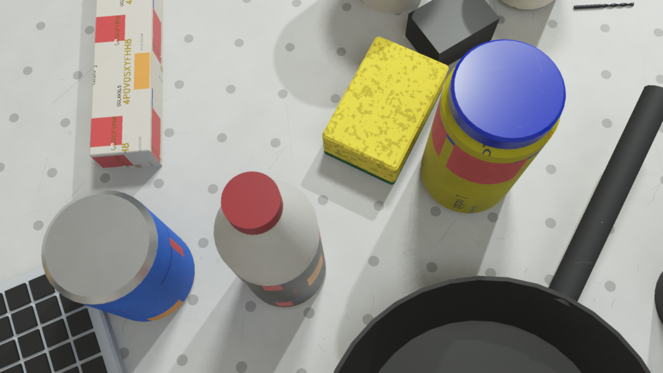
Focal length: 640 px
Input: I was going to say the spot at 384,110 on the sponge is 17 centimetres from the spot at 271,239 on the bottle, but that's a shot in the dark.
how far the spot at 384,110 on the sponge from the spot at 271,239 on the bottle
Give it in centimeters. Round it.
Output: 20
